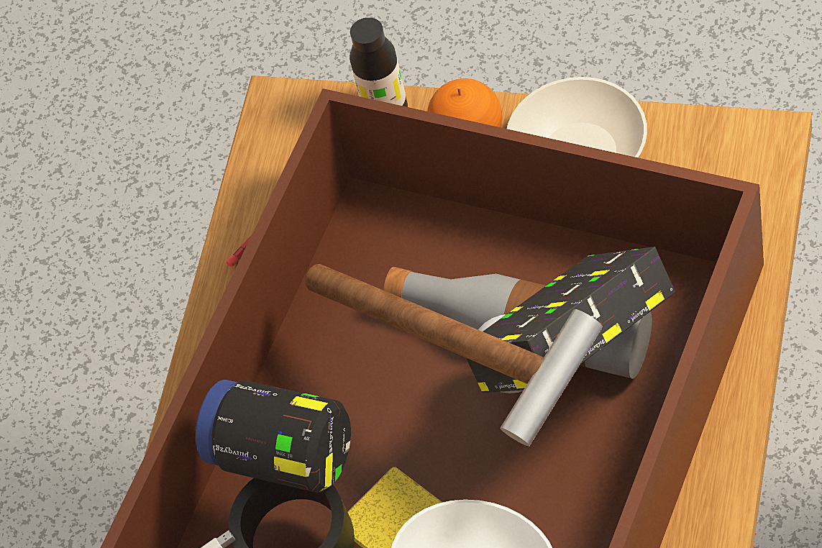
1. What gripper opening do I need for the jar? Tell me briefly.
Around 0.08 meters across.
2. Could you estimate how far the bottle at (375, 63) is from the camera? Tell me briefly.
It's 2.38 meters away.
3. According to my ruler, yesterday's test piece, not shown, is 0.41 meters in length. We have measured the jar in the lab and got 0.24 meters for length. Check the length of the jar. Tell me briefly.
It's 0.24 meters.
